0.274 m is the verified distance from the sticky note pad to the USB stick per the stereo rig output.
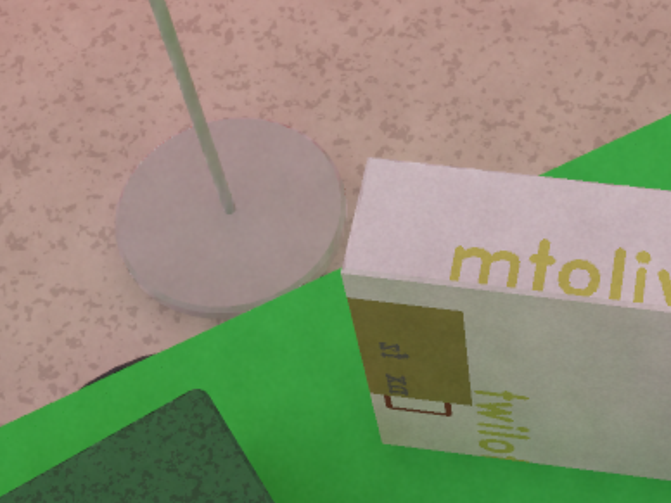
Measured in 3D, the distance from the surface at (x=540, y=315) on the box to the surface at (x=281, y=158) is 0.723 m.
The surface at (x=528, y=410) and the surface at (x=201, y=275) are 0.649 m apart.
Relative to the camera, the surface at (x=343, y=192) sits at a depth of 0.978 m.
